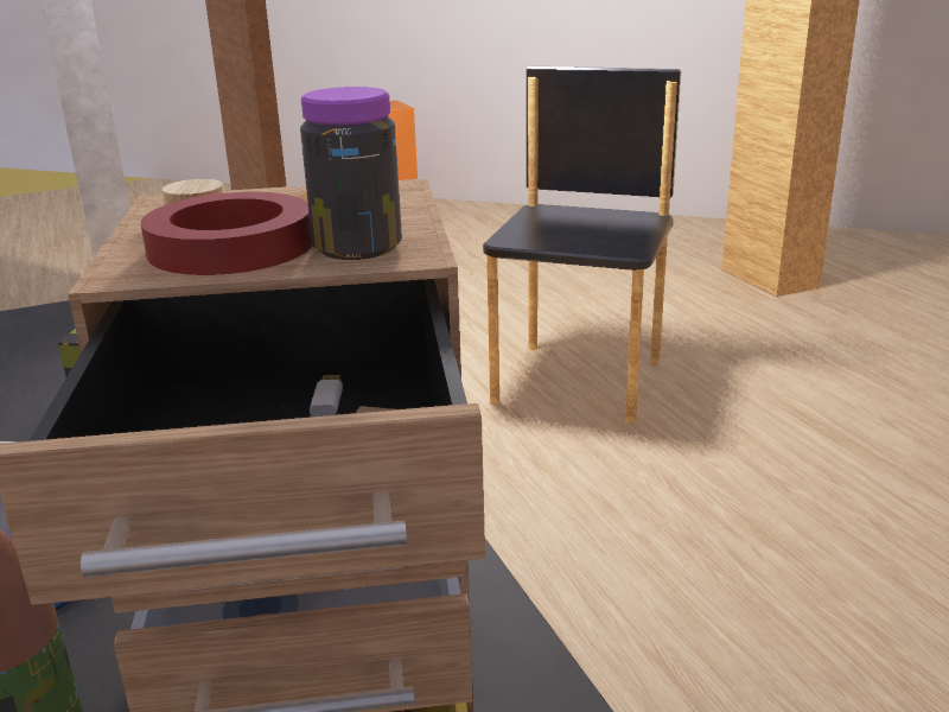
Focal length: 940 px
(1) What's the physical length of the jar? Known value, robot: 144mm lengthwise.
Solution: 144mm
